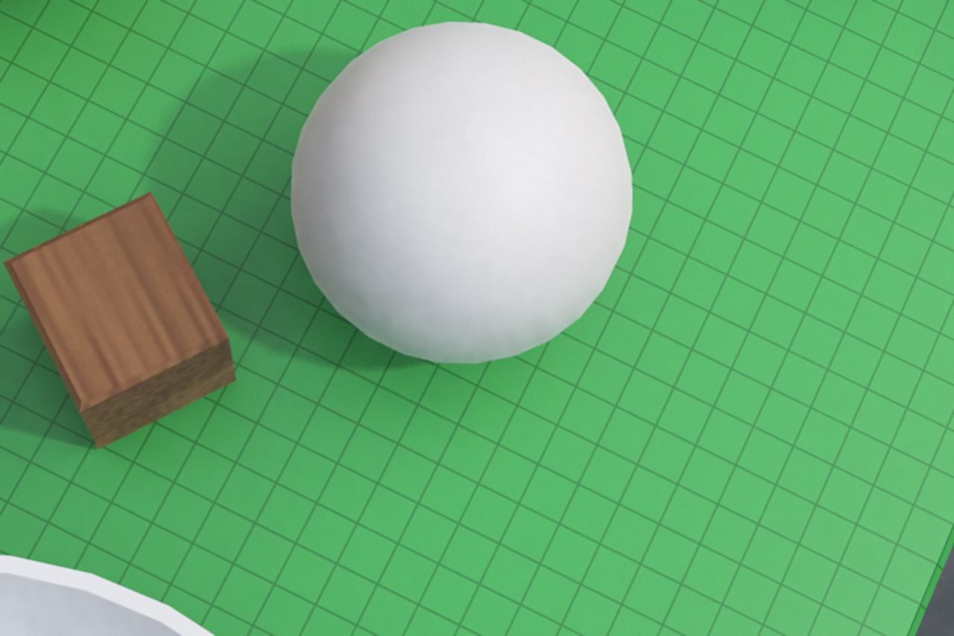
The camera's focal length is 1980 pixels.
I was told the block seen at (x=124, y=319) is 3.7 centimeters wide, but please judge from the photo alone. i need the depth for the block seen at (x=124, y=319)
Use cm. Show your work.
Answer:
Actual size ≈ 3.1 cm
Opposite edges: (51, 355), (198, 280)
Size in pixels = √((198 - 51)² + (355 - 280)²) = 165 px
Distance from the camera = focal length · actual size / size in pixels = 1980 · 3.1 / 165 = 37.2 cm
